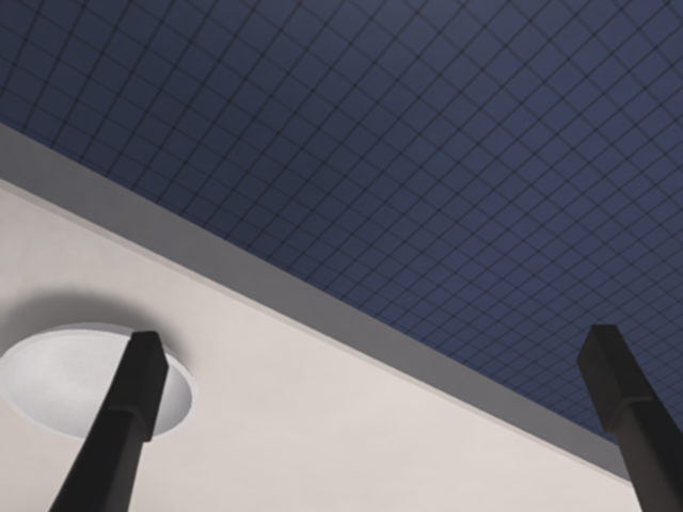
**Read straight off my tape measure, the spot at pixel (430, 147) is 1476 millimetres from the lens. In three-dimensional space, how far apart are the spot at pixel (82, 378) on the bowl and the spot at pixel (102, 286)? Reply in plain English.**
Straight line: 73 millimetres.

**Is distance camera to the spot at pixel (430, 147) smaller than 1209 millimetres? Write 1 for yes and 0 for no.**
0

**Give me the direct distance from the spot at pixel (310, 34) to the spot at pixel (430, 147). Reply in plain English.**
Straight line: 418 millimetres.

